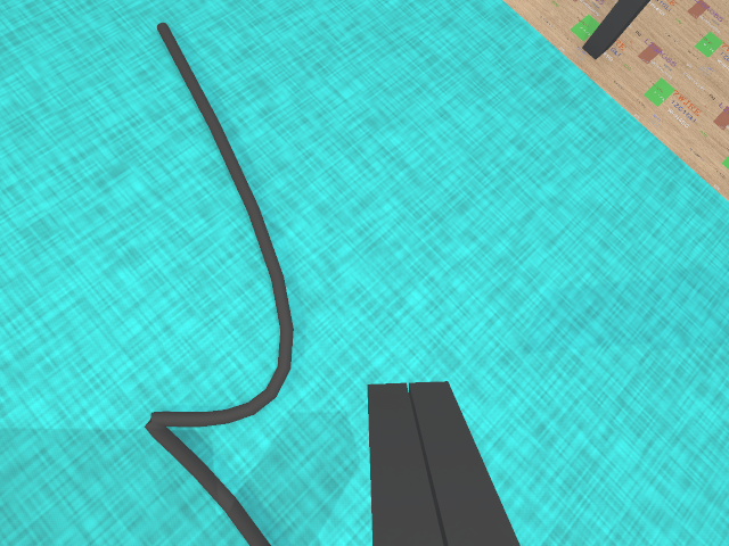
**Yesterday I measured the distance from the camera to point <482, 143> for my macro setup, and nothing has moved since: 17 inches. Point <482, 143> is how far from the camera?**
17 inches

